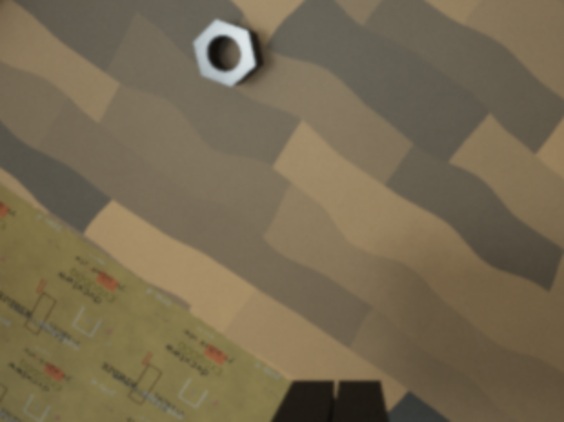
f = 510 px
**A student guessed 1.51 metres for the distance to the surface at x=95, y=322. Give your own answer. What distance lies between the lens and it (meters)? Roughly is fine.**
1.42 metres.

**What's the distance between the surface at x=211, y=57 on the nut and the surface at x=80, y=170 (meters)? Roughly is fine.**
0.06 metres.

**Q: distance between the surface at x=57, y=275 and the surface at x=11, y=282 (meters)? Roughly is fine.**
0.13 metres.

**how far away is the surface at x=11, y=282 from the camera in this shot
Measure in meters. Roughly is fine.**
1.46 metres.

